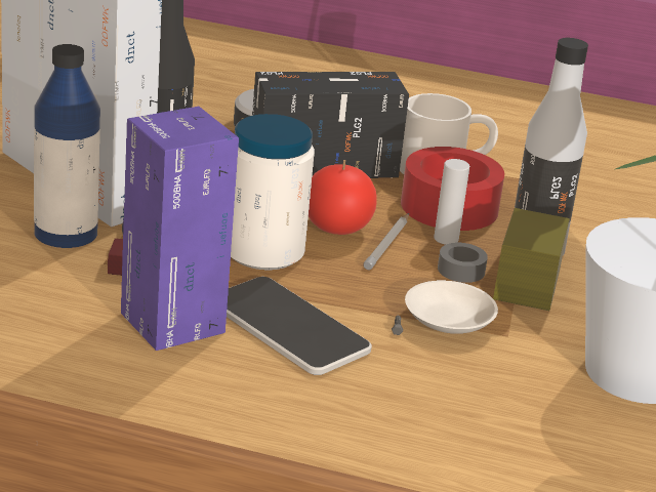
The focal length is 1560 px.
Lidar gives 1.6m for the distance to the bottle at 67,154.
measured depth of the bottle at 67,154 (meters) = 1.6
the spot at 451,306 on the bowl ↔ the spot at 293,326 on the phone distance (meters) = 0.2
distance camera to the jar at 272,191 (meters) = 1.6
